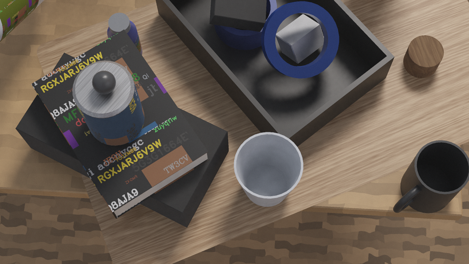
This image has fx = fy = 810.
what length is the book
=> 21.4 centimetres
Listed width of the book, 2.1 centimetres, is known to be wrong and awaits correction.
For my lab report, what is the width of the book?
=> 14.5 centimetres
